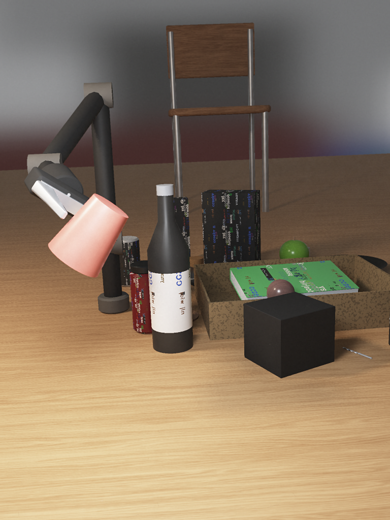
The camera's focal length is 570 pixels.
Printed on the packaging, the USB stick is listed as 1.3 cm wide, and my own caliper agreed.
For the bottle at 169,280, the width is 7 cm.
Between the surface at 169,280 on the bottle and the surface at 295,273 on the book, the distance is 38 cm.
